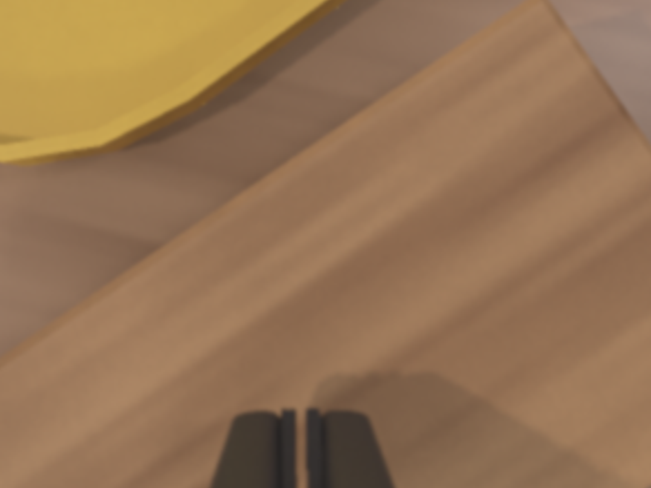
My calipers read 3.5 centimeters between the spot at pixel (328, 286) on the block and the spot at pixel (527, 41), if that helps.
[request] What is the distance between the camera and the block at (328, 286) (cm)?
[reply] 11.2 centimeters
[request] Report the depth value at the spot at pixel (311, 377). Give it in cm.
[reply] 11.2 centimeters
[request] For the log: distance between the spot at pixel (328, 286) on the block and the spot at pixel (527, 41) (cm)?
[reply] 3.5 centimeters
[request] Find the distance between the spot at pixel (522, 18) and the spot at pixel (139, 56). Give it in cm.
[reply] 5.9 centimeters
